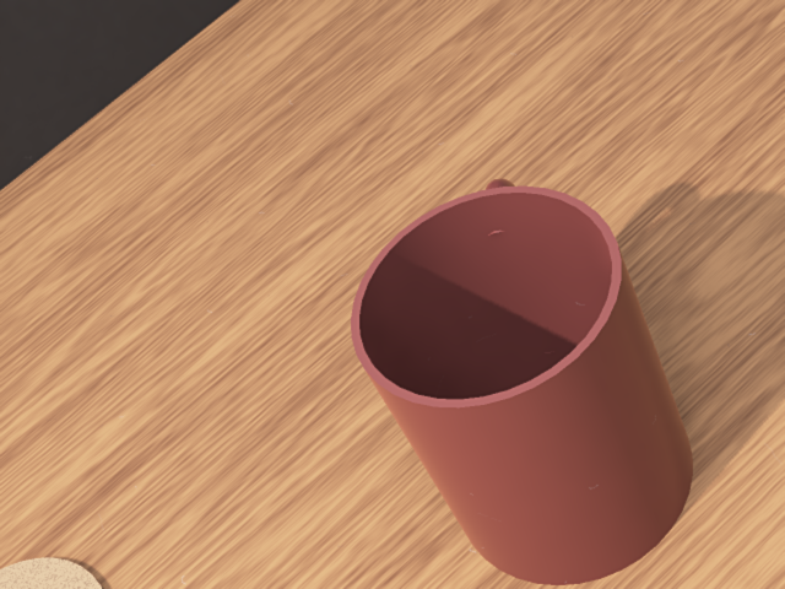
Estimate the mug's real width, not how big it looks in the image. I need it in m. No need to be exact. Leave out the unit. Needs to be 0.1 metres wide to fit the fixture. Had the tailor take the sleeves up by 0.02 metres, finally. 0.09
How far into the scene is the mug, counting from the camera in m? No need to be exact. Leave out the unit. 0.44
